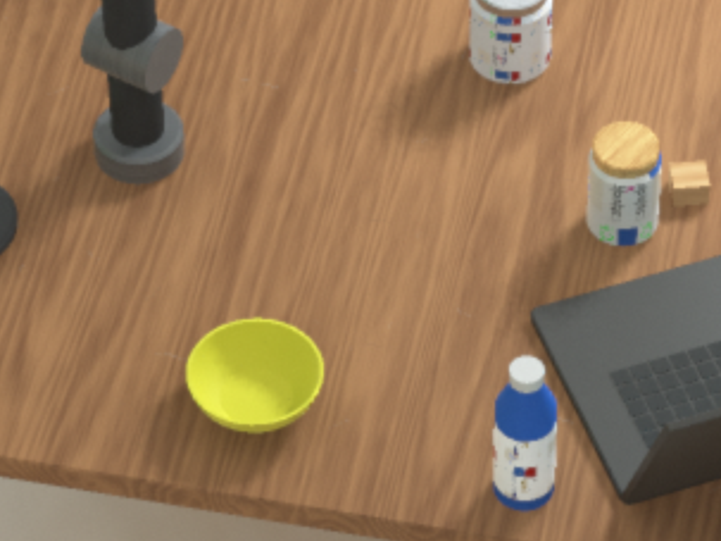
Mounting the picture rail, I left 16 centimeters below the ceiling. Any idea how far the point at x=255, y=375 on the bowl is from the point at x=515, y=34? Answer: The 3D distance between the point at x=255, y=375 on the bowl and the point at x=515, y=34 comes to 44 centimeters.
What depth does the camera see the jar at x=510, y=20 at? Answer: Along the camera's viewing axis, the jar at x=510, y=20 is 415 centimeters out.
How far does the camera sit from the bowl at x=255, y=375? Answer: The depth of the bowl at x=255, y=375 is 398 centimeters.
